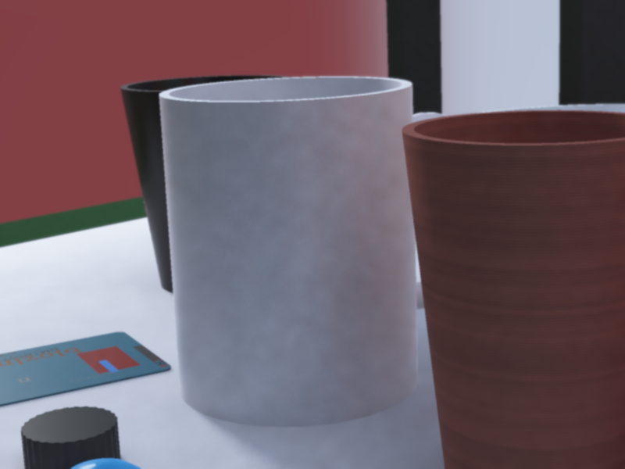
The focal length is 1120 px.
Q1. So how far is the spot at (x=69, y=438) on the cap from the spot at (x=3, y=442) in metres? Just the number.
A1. 0.041

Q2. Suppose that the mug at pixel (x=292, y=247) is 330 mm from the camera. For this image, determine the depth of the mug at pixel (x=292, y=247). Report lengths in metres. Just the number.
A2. 0.33

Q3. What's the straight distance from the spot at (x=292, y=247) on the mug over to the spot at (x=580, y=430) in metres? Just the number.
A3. 0.104

